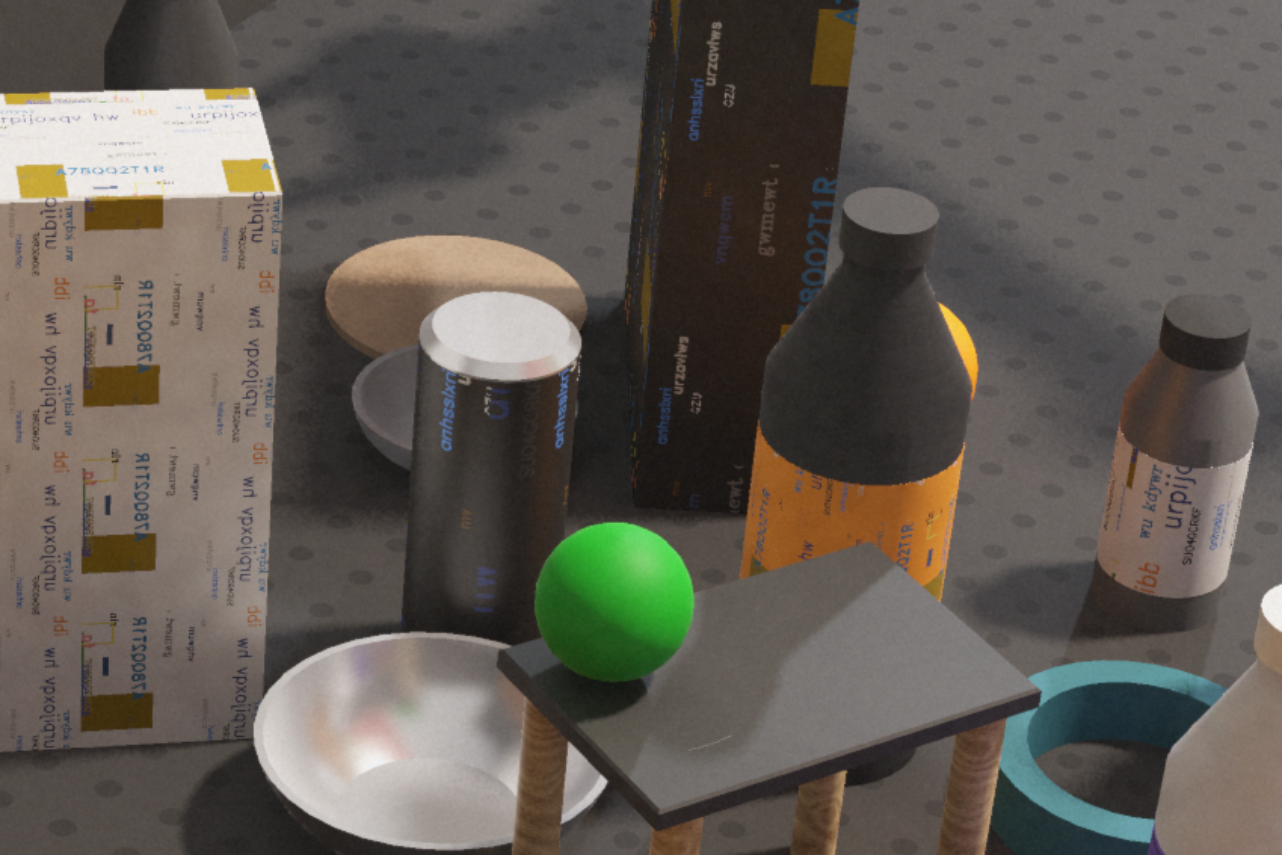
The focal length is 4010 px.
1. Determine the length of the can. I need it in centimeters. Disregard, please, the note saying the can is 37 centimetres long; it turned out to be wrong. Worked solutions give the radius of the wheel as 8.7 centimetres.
11.6
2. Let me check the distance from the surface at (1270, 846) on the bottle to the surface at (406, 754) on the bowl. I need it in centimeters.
33.3
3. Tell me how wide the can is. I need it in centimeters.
5.2
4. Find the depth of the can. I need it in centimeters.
130.2
